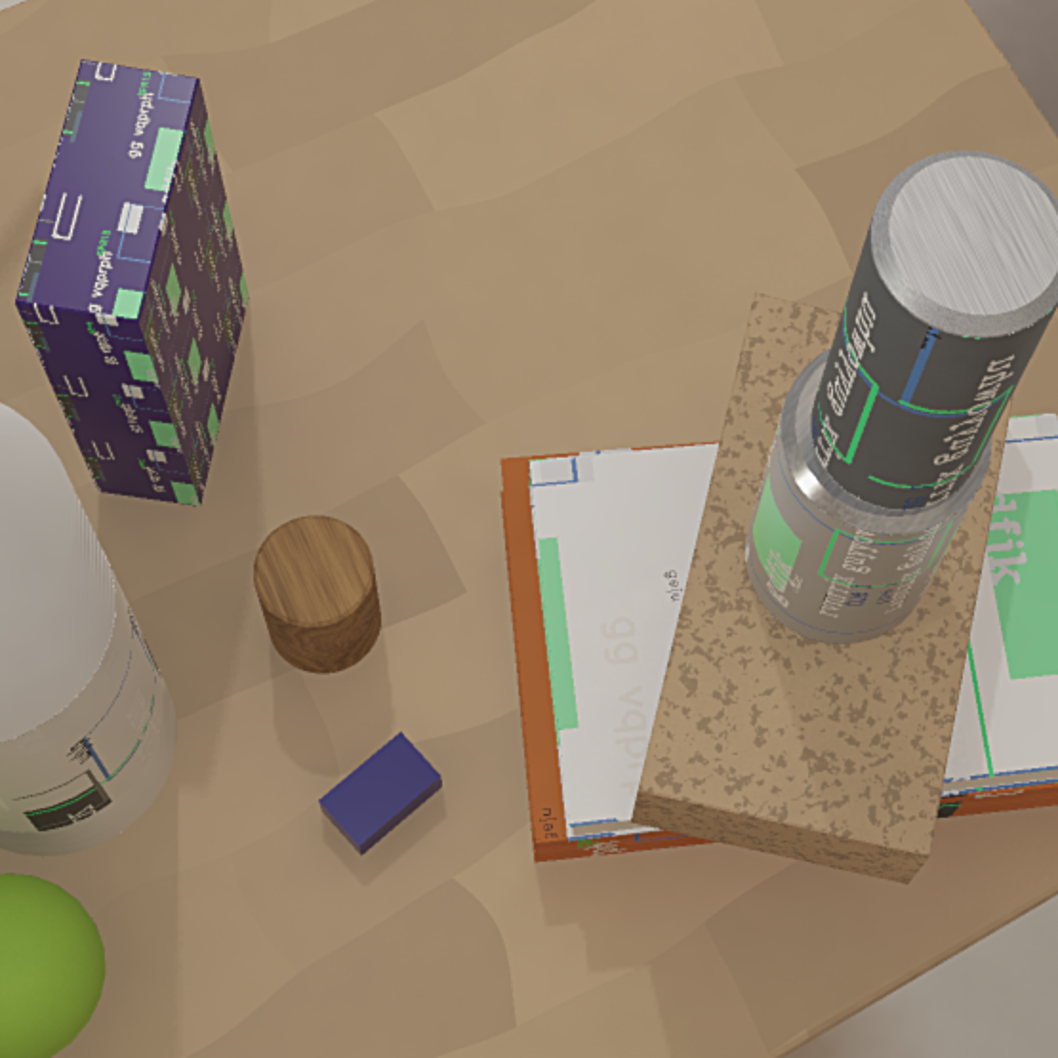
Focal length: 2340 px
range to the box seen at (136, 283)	762 mm
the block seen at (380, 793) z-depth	867 mm
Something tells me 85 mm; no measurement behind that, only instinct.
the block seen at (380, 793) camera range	867 mm
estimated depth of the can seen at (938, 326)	587 mm
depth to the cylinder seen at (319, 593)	846 mm
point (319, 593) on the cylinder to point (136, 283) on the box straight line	141 mm
